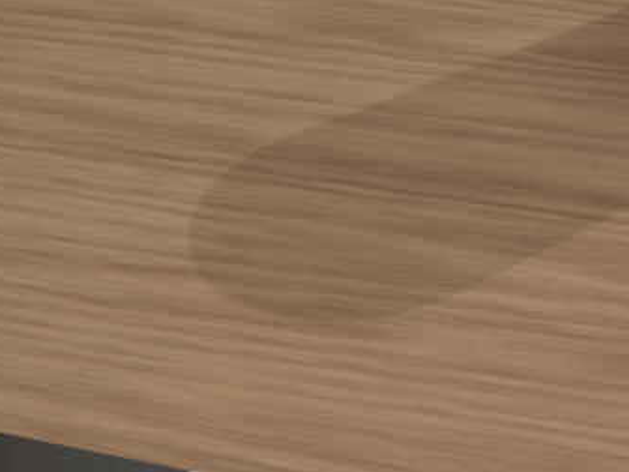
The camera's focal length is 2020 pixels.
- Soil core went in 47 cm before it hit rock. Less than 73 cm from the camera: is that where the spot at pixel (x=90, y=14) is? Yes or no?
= Yes.
